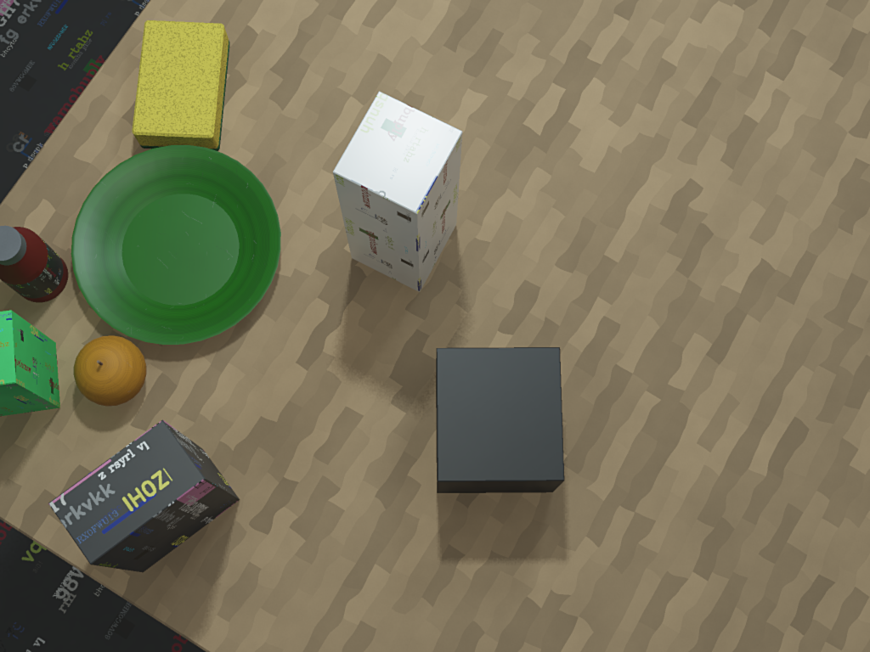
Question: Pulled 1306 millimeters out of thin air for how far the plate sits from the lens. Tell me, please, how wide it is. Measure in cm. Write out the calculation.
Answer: Distance from the camera ≈ 104.2 cm
Edges: (71, 244), (280, 244)
Size in the image = 280 - 71 = 209 px
Focal length ≈ 1180 px
Real size = distance from the camera × size in the image / focal length = 104.2 × 209 / 1180 = 18.5 cm
